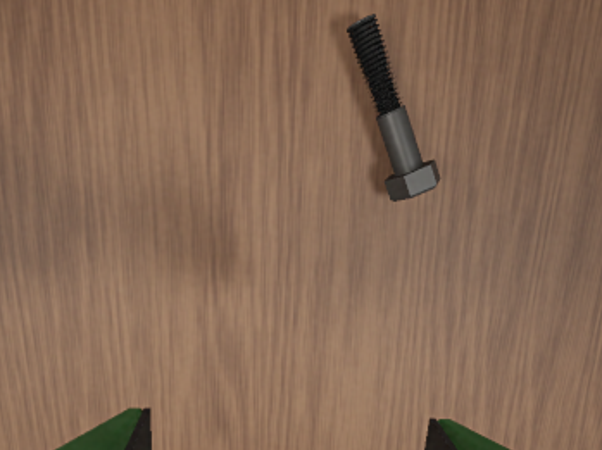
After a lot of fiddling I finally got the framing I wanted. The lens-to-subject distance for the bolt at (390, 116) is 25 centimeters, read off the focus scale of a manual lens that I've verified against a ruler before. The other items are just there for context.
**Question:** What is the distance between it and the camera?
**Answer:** 25 centimeters, going by the figure you gave.

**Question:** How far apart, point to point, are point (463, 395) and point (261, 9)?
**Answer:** Straight line: 23.7 centimeters.

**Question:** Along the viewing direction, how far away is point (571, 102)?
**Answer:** 28 centimeters from the camera.

